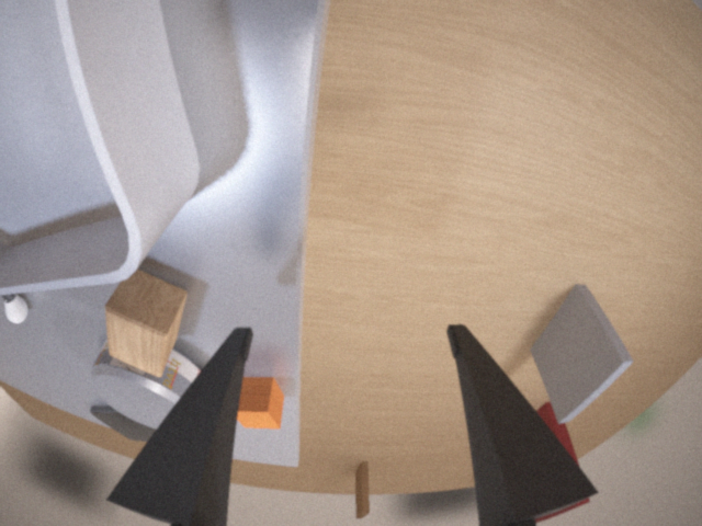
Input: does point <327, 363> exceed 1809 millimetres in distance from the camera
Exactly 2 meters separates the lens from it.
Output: yes
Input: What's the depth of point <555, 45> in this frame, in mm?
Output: 874 millimetres
